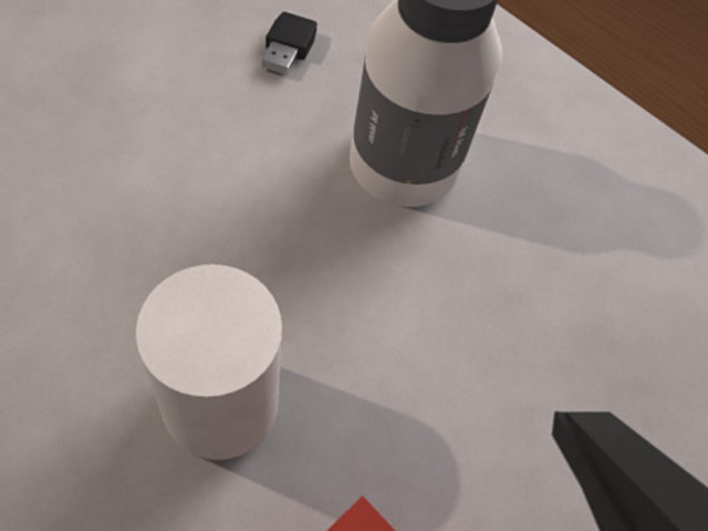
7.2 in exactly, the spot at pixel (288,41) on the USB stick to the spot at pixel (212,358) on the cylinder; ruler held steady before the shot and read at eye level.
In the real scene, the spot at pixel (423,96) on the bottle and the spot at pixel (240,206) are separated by 3.5 in, point to point.
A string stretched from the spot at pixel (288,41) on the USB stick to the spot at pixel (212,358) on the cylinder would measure 7.2 in.
